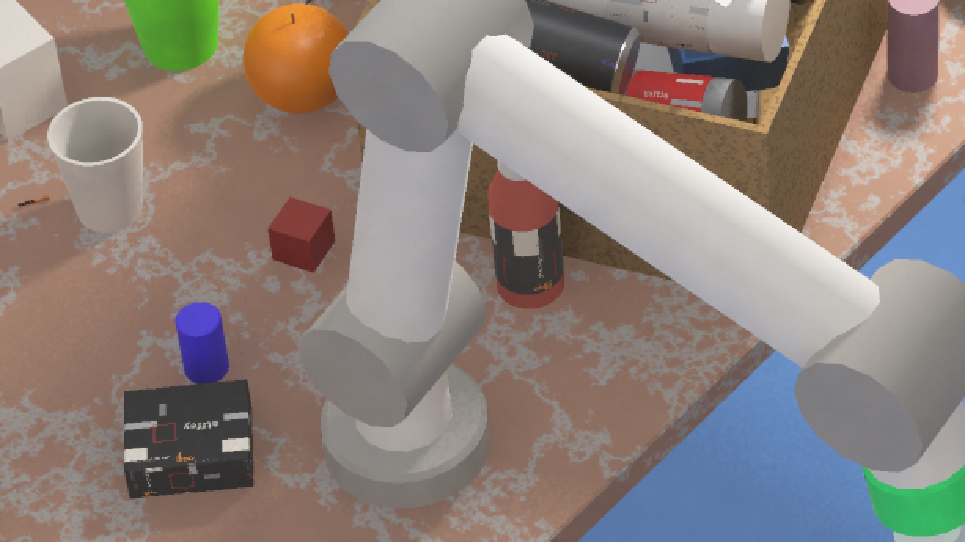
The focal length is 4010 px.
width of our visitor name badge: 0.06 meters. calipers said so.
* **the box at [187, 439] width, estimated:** 0.08 meters
